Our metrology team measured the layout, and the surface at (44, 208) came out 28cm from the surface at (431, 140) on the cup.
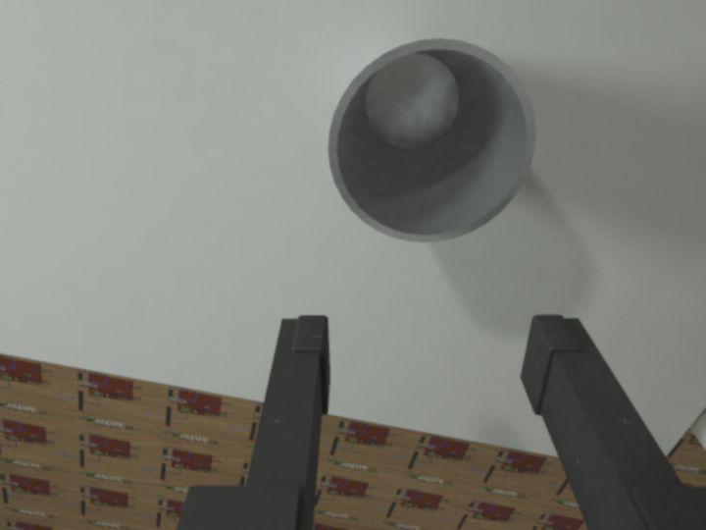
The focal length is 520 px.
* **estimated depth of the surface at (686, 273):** 39.4cm.
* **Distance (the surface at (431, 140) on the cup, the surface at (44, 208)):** 28cm.
